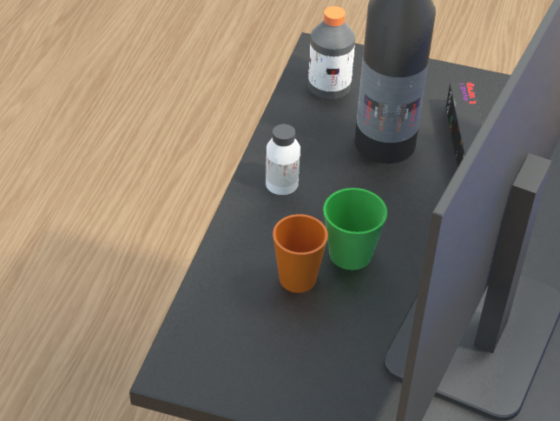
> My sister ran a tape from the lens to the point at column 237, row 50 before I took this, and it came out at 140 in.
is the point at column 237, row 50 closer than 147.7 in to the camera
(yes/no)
yes
